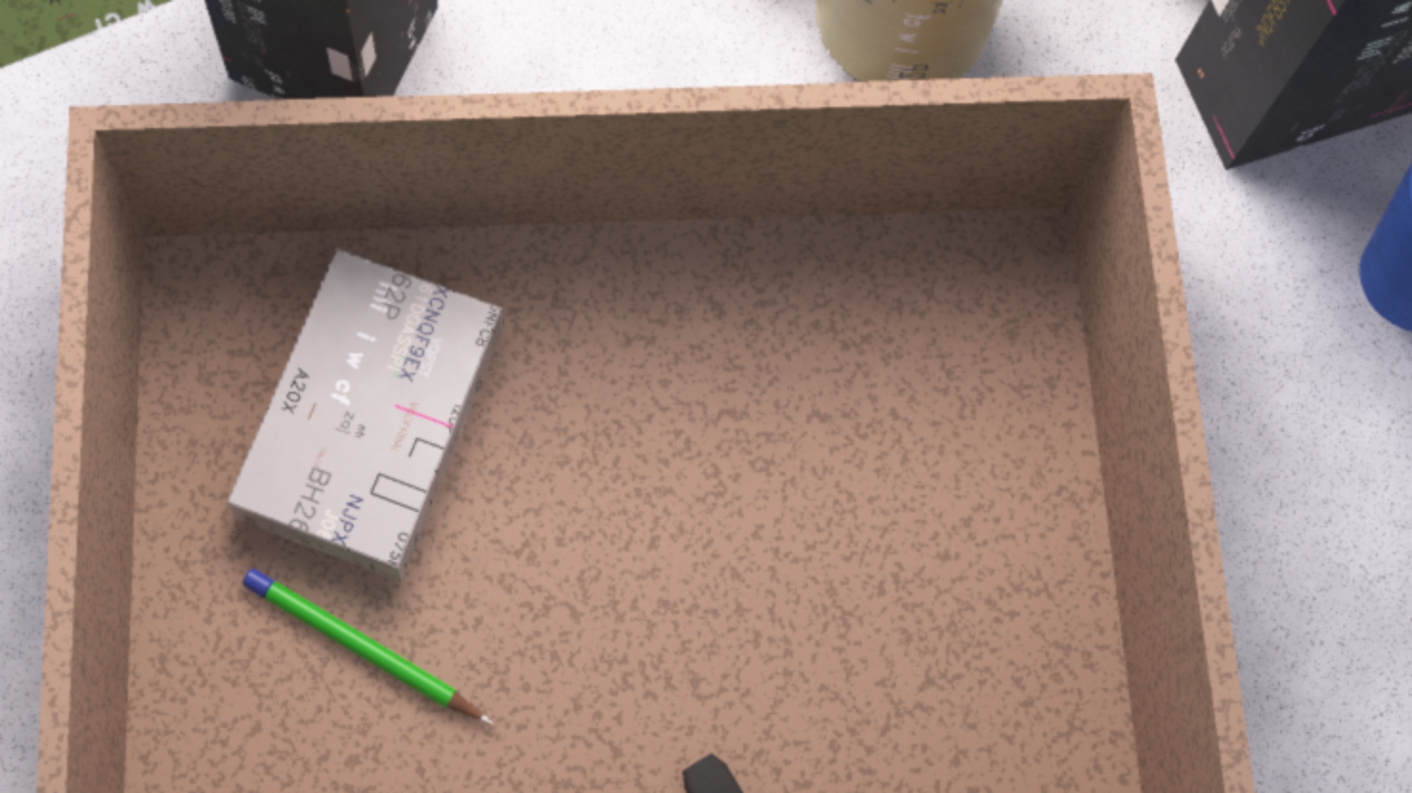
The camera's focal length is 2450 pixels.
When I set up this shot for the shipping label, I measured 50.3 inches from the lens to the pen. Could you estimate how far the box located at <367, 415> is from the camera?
51.2 inches
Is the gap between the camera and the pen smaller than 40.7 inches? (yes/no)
No
